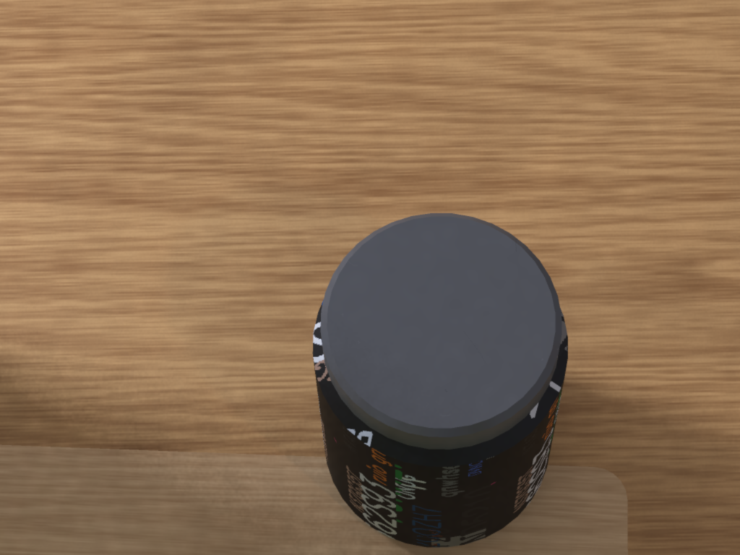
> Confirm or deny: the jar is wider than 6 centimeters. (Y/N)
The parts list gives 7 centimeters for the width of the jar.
Y.
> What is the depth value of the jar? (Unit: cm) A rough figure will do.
It's 57 centimeters away.
